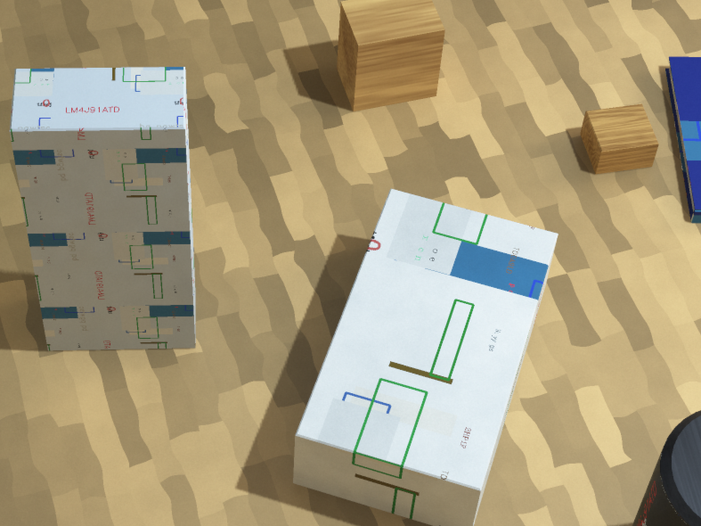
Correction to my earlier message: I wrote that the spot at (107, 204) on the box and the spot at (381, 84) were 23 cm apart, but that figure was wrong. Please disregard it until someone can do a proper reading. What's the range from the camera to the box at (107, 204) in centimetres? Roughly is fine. 79 cm
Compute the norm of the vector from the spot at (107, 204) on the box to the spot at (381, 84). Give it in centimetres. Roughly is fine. 25 cm
